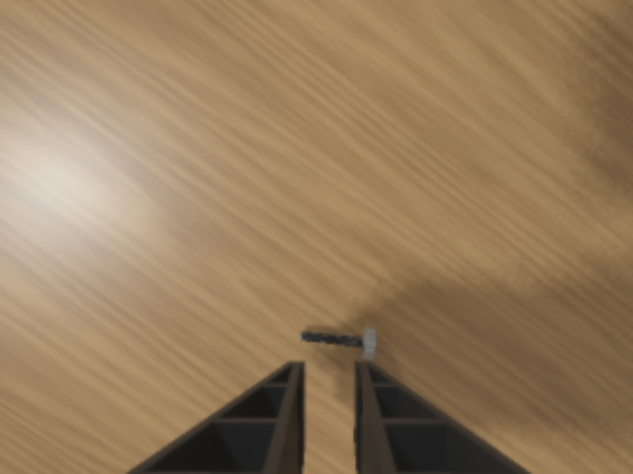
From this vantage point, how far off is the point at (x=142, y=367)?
148 mm
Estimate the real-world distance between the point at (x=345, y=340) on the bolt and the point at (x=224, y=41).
70 mm
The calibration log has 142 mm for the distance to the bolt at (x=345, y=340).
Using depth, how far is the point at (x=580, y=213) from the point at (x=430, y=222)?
34 mm
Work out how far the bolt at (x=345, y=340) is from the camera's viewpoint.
142 mm
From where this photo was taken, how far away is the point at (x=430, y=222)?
143 mm
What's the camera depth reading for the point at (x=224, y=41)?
139 mm
